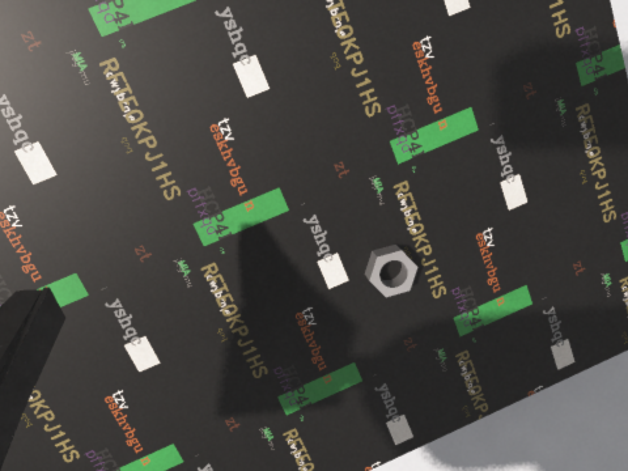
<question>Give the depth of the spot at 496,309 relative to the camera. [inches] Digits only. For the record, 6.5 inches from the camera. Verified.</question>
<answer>6.5</answer>
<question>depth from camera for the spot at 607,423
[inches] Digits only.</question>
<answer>7.7</answer>
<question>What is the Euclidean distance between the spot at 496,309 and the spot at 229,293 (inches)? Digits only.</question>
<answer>2.8</answer>
